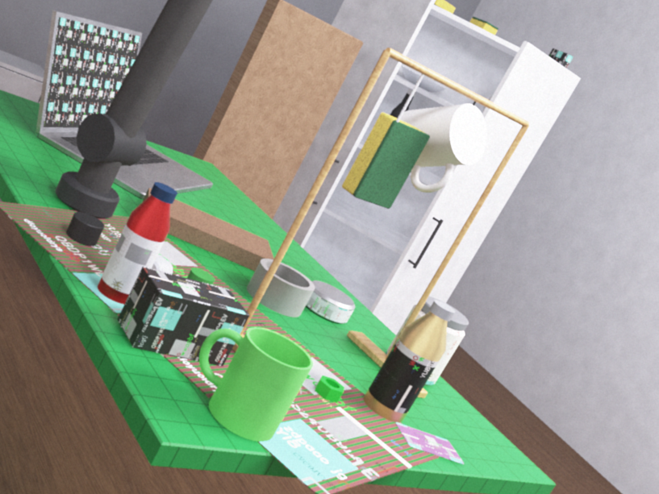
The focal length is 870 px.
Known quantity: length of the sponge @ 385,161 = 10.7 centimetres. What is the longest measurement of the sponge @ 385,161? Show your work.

Physical span = 10.7 cm (from the question)
Answer: 10.7 cm
